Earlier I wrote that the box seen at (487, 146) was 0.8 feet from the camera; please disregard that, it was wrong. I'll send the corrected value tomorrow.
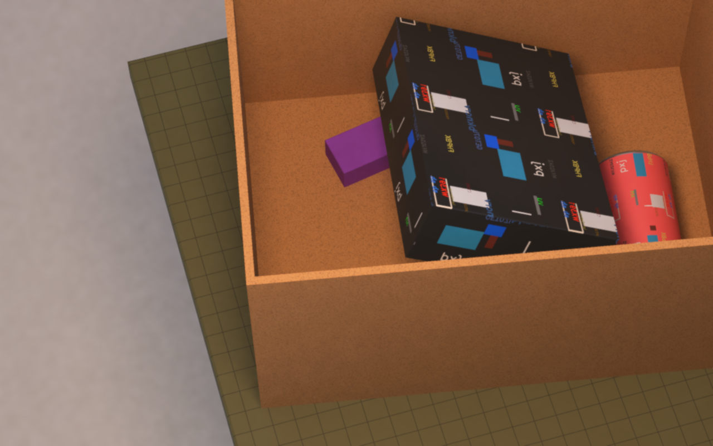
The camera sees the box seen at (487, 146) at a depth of 5.9 feet.
